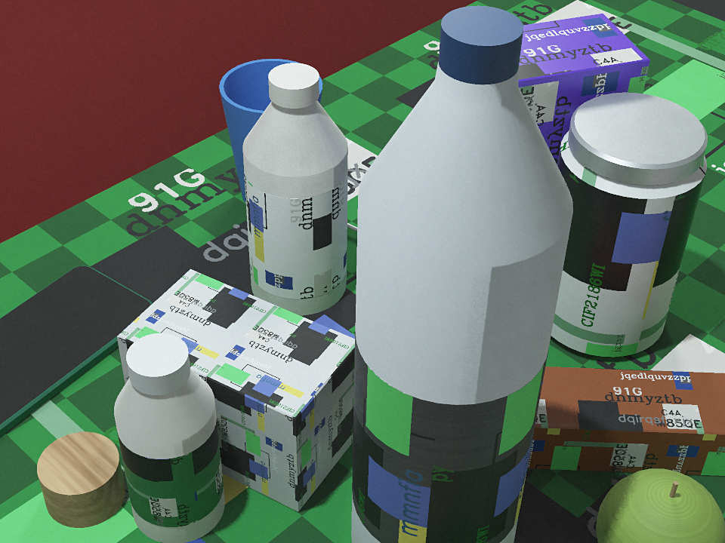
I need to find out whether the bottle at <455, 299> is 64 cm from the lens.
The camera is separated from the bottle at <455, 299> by 44 cm.
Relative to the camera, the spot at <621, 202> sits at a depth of 63 cm.
